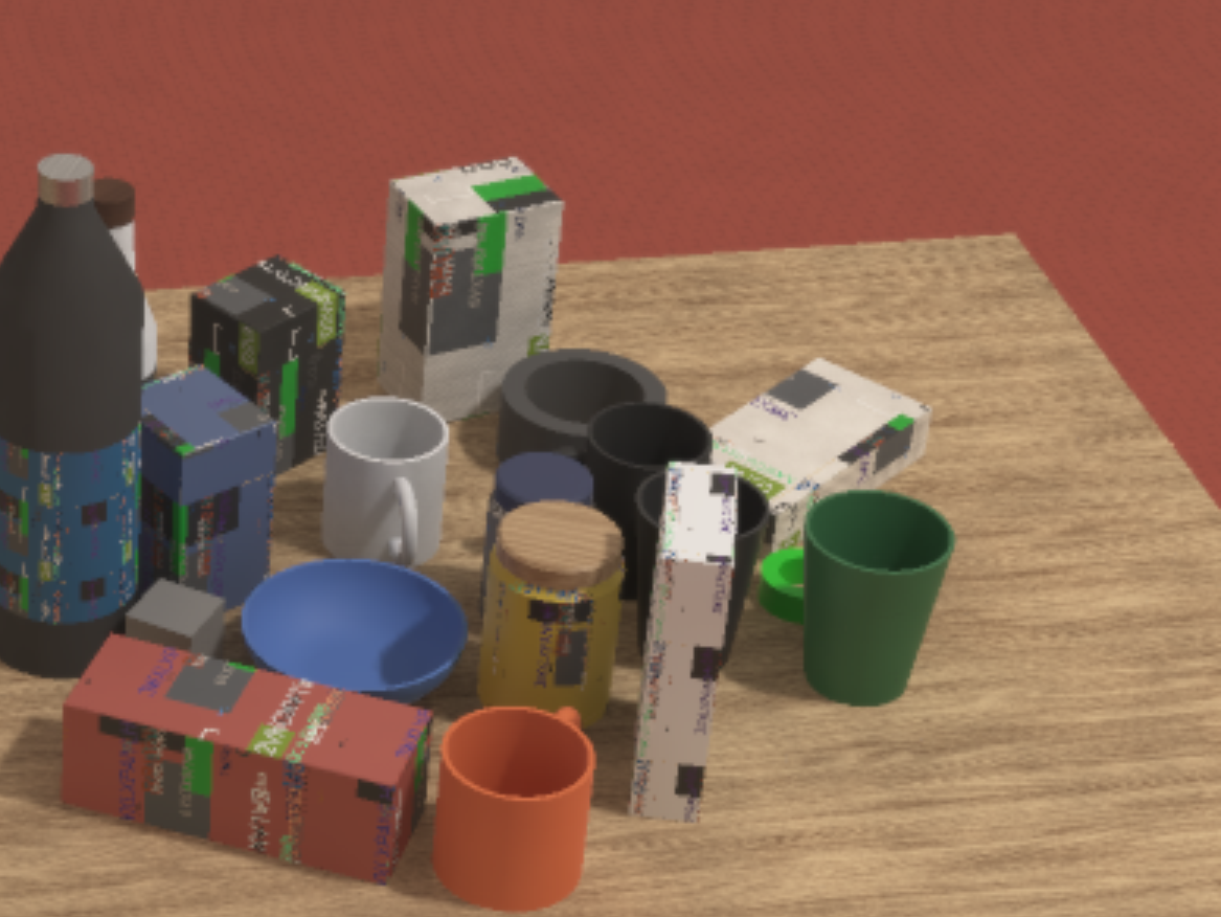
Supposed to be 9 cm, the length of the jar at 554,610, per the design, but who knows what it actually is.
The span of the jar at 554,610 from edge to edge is 7 cm.
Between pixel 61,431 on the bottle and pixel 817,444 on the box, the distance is 53 cm.
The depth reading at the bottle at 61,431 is 192 cm.
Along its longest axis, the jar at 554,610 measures 12 cm.
